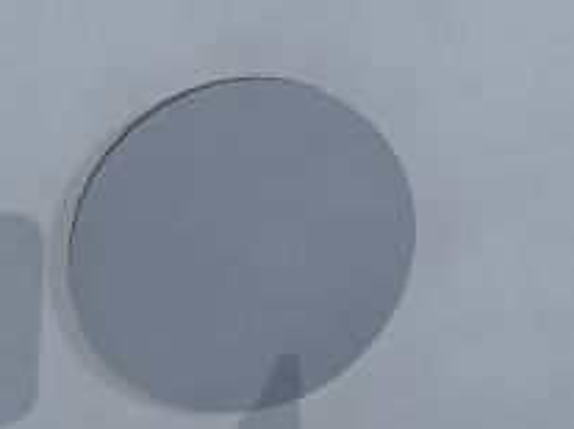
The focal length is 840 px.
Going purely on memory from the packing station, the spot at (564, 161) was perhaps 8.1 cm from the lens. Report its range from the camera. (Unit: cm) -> 24.7cm
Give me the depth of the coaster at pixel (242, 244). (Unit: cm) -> 22cm
